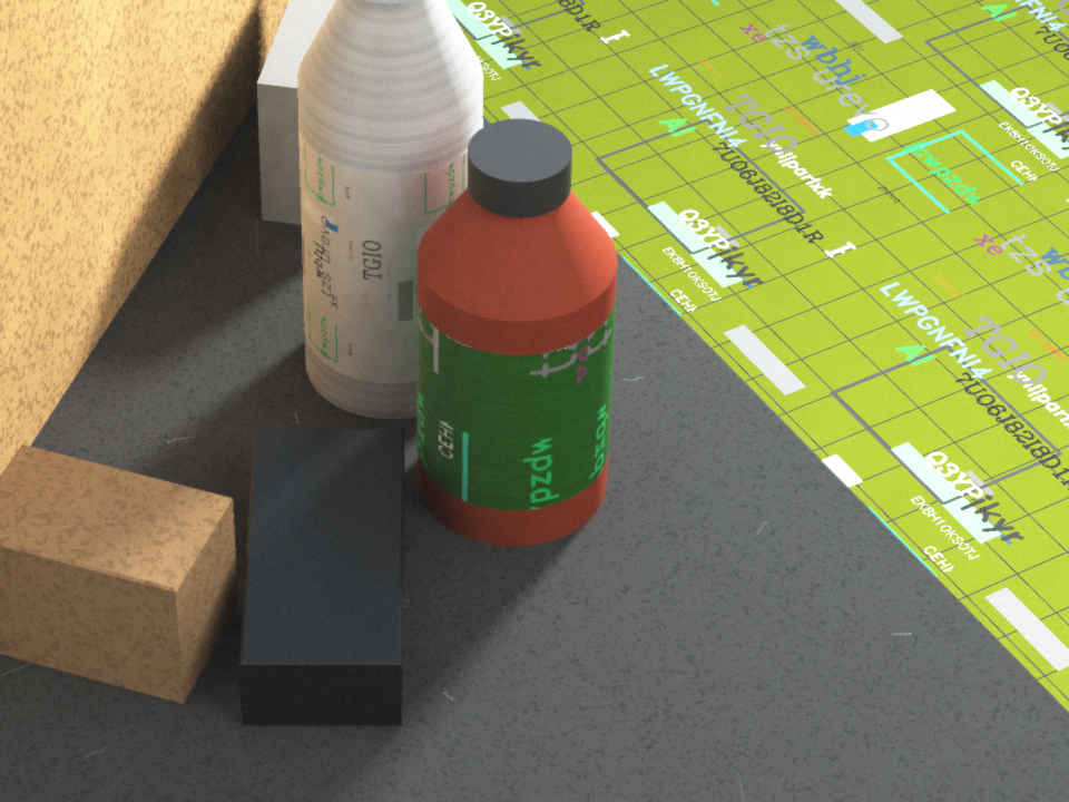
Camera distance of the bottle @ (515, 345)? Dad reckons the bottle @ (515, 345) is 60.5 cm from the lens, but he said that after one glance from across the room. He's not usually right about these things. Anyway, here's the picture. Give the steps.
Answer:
True size ≈ 5.8 cm
Endpoints: (417, 329), (614, 334)
Size in the image = √((614 − 417)² + (334 − 329)²) = 197 px
Focal length ≈ 3420 px
Depth = focal length × true size ÷ size in the image = 3420 × 5.8 ÷ 197 = 100.7 cm
